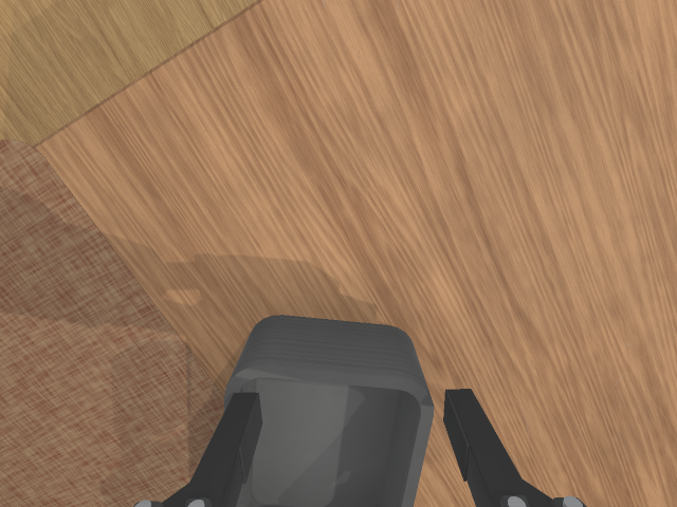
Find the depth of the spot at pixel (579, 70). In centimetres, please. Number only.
16.5
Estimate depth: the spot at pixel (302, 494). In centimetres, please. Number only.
23.7
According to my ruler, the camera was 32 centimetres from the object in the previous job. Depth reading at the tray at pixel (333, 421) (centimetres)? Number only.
22
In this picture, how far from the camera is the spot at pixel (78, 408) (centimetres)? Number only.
22.2
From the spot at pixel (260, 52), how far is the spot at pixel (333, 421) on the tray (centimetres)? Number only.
19.7
